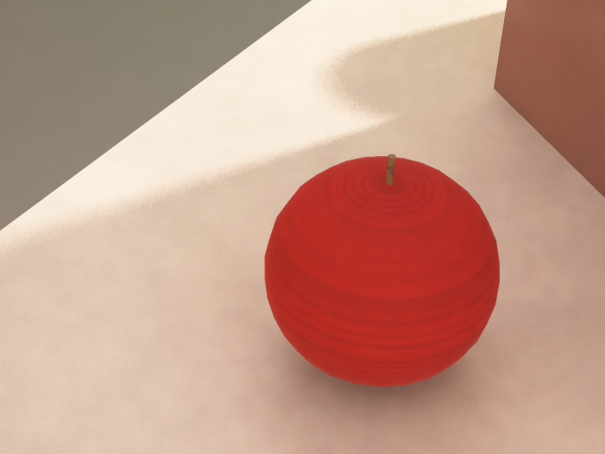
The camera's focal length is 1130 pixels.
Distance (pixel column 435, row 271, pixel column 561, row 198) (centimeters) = 15
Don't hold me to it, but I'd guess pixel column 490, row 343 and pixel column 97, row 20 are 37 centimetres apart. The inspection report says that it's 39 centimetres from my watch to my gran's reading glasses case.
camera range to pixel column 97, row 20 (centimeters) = 249
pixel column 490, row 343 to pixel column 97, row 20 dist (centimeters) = 220
